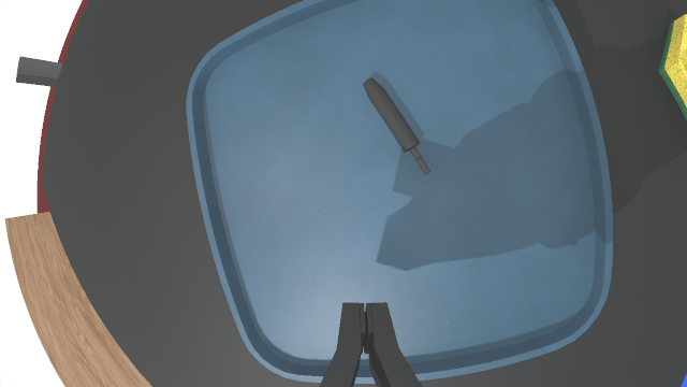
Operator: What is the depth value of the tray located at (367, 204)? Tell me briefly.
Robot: Along the camera's viewing axis, the tray located at (367, 204) is 0.131 m out.
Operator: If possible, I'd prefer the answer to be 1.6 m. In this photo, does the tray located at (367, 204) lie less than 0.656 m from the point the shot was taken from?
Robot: Yes.
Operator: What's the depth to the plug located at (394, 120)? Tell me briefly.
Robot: Seen from the camera, the plug located at (394, 120) lies at a depth of 0.116 m.
